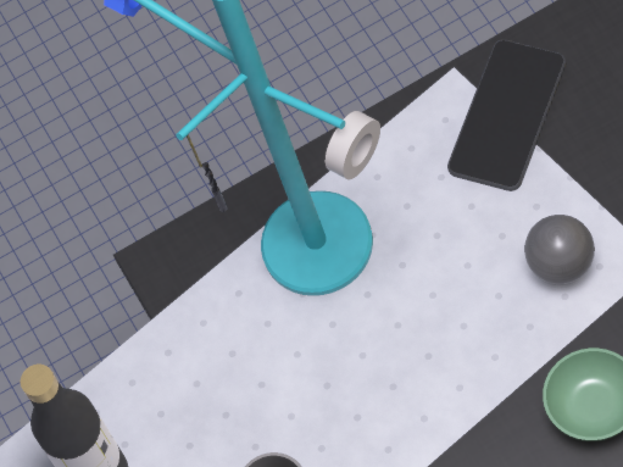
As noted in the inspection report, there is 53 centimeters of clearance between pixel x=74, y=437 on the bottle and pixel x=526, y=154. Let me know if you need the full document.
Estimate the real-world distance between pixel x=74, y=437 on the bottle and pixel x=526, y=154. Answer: The direct distance between pixel x=74, y=437 on the bottle and pixel x=526, y=154 works out to 53 centimeters.
